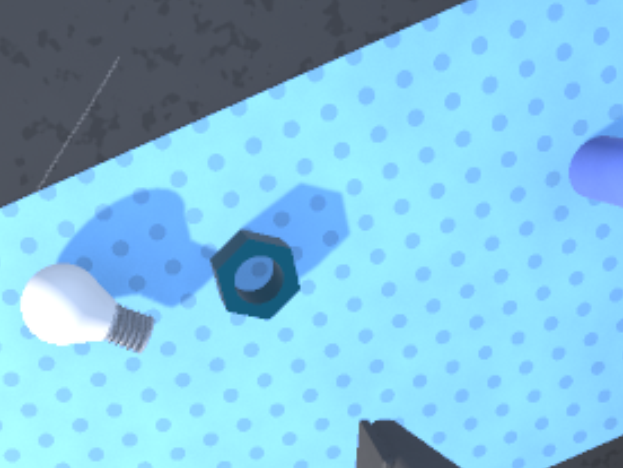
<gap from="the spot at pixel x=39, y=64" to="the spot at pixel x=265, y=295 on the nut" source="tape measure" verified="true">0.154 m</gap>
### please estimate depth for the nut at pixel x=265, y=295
The depth is 0.339 m.

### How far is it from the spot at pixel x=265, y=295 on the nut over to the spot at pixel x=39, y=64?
According to the information above, 0.154 m.

